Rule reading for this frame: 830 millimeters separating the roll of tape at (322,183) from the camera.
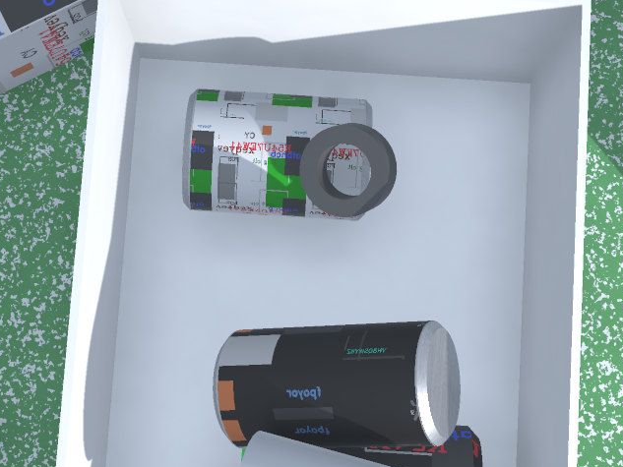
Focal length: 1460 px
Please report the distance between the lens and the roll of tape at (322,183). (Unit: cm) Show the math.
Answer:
Depth ≈ 83.0 cm (given)
So the depth is 83.0 cm.
